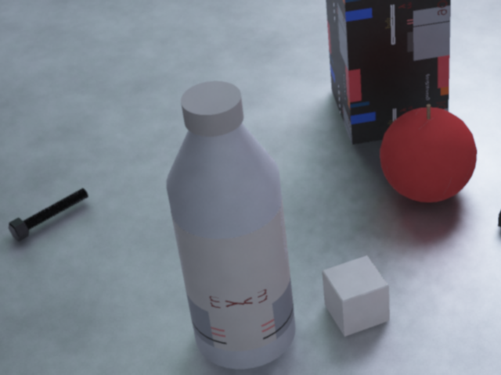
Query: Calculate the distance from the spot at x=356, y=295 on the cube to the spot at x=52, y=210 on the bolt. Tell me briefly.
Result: Estimated: 233 mm.
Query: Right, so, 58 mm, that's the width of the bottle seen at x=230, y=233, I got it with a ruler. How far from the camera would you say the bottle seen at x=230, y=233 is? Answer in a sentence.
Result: The camera is 554 mm from the bottle seen at x=230, y=233.
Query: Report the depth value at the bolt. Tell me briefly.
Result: 729 mm from the camera.
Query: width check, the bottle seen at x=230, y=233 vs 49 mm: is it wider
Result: yes
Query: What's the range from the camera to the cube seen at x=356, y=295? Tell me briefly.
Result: Depth: 617 mm.
